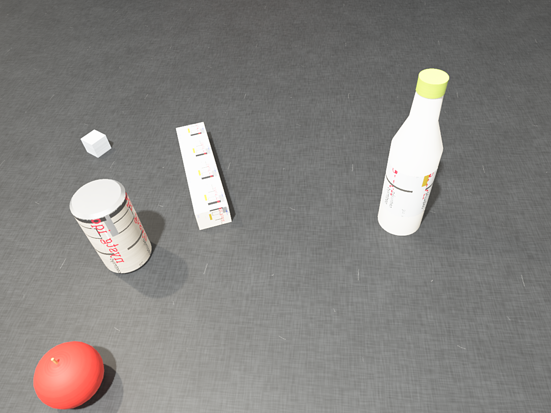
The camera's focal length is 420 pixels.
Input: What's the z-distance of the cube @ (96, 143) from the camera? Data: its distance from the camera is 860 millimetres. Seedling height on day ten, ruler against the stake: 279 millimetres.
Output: 860 millimetres
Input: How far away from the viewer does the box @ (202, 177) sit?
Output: about 758 millimetres
